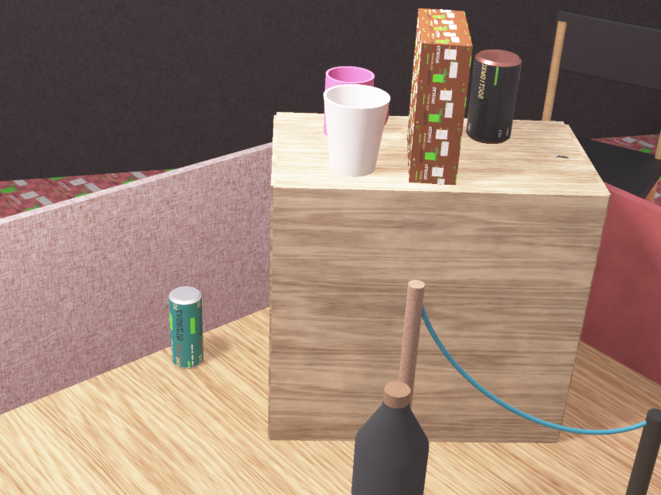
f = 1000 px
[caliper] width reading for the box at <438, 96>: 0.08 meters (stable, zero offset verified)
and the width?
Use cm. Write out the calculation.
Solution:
Physical size ≈ 8.0 cm (as stated)
Answer: 8.0 cm
